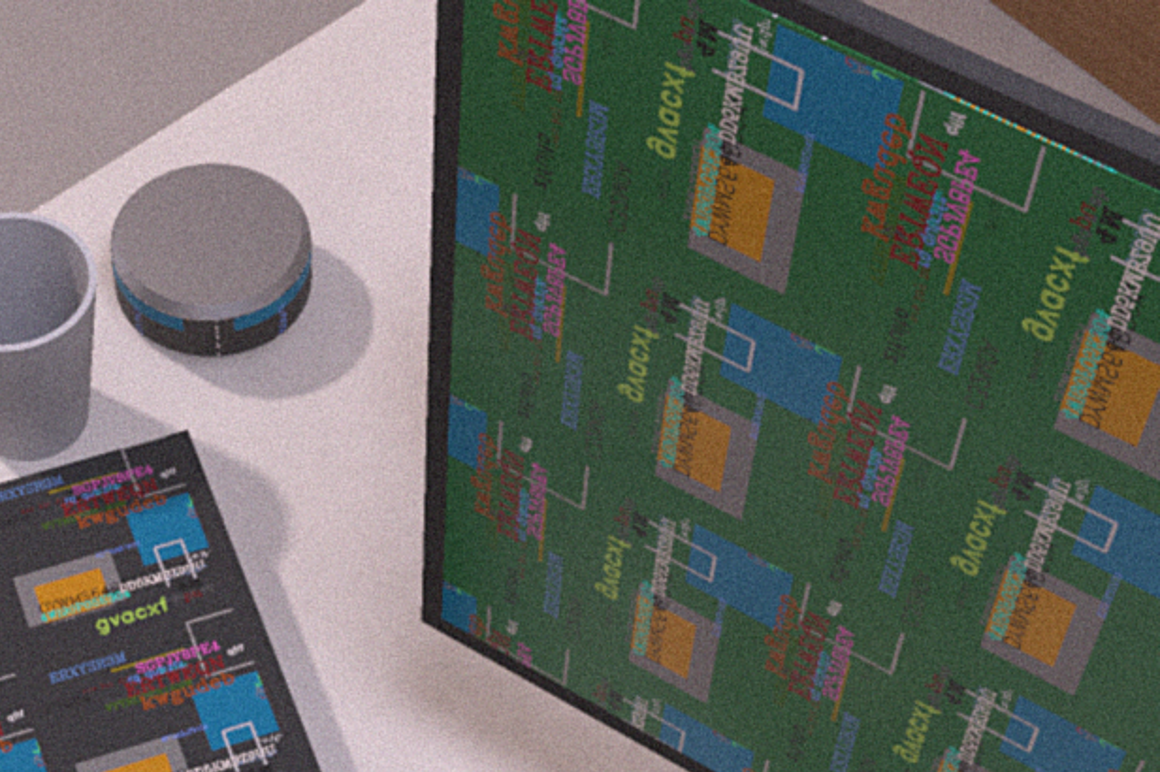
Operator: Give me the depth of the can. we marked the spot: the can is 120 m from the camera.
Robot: About 119 centimetres, going by the photo. Is 120 m a typo?
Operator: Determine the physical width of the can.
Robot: 8 centimetres
